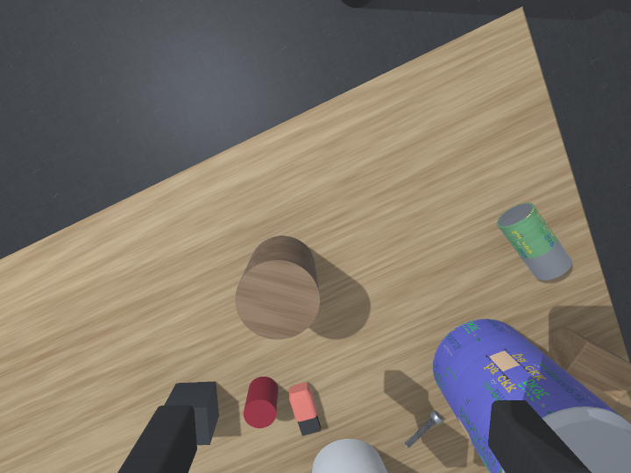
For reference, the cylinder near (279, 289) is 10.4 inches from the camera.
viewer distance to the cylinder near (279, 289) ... 10.4 inches
